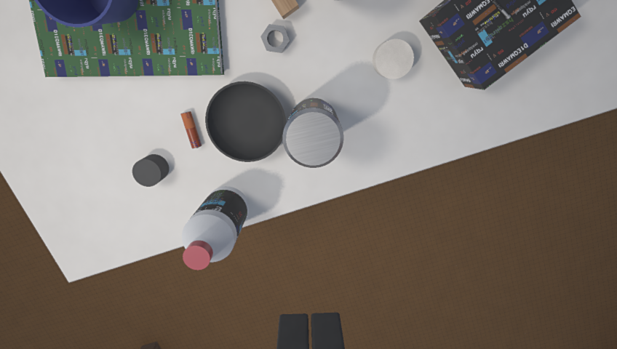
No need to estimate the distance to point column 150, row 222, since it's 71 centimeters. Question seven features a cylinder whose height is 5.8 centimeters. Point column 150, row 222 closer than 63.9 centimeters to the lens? Nope.
